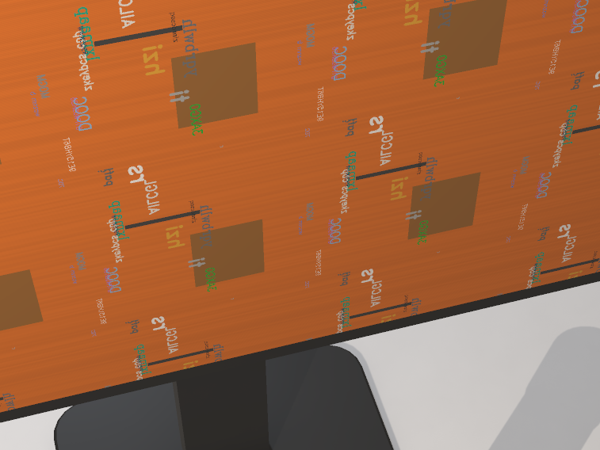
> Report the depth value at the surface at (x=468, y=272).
0.739 meters
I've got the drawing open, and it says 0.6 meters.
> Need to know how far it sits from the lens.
0.6 meters
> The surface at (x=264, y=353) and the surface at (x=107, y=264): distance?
0.111 meters
